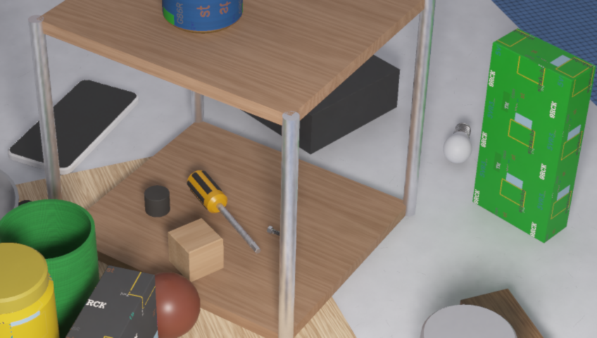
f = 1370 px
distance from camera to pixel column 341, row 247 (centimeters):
124.7
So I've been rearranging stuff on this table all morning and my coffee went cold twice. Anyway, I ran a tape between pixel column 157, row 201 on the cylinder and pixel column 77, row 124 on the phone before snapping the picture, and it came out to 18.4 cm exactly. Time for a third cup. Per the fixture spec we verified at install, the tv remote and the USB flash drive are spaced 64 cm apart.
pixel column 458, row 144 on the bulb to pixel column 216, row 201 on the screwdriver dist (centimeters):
25.8
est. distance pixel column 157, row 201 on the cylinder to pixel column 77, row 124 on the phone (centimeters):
18.4
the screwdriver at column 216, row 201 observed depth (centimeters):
127.3
